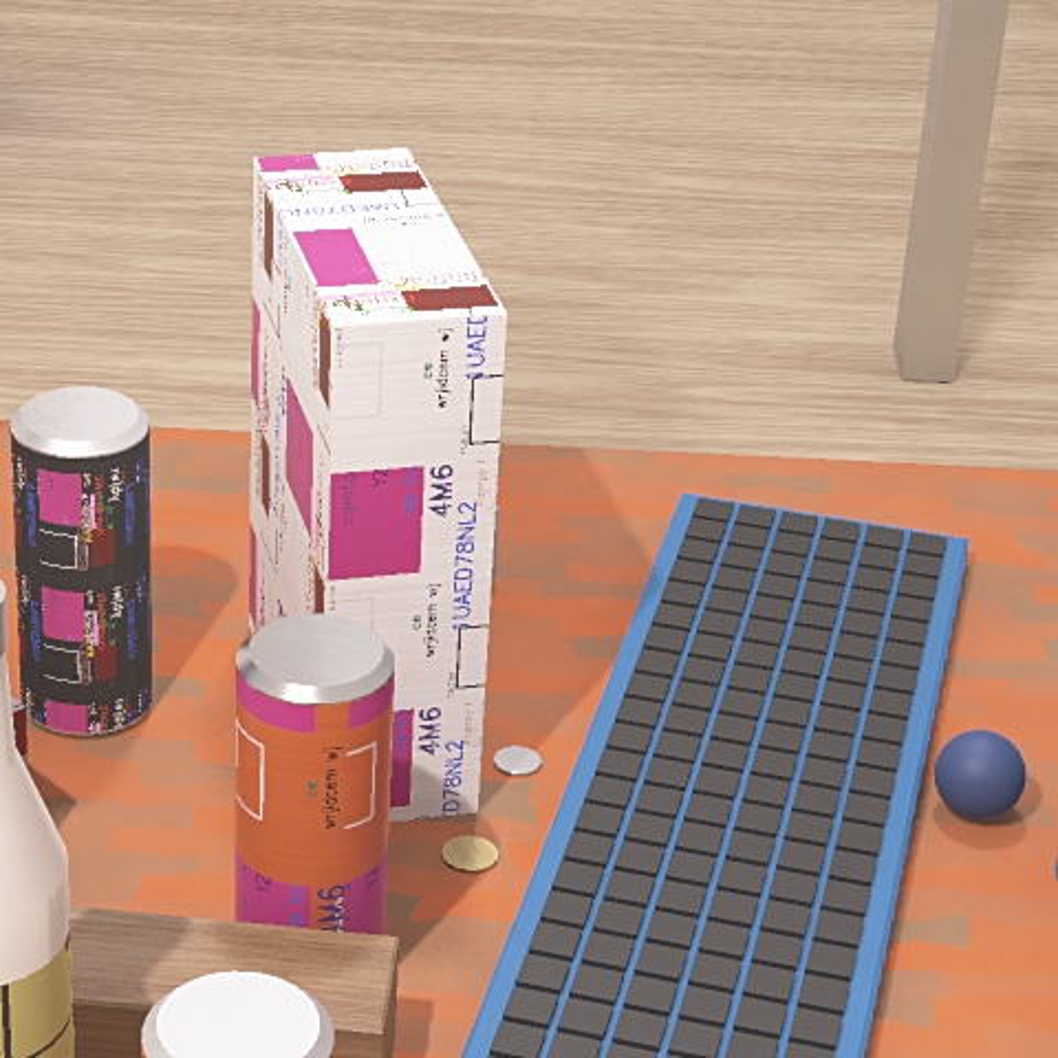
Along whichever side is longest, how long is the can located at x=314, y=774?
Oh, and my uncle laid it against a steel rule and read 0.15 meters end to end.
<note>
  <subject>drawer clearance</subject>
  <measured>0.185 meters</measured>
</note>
0.15 meters.
